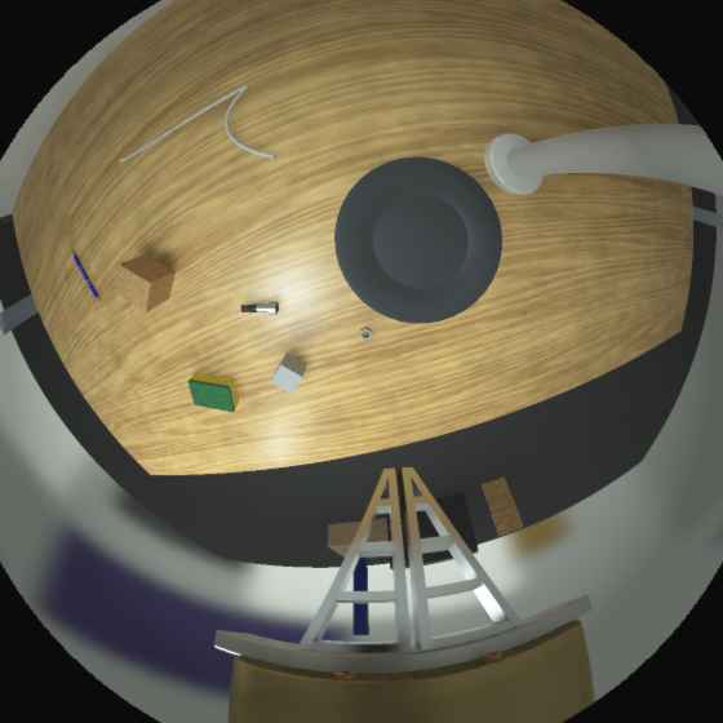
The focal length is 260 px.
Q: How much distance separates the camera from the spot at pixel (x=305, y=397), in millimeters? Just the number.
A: 434
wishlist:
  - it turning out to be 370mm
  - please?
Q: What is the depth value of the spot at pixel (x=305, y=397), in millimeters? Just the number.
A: 434
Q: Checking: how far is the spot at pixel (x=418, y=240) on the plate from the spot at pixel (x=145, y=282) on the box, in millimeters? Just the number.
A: 379
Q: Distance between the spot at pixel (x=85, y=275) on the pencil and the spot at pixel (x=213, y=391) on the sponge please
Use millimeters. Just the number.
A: 393
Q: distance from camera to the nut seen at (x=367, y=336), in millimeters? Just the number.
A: 371
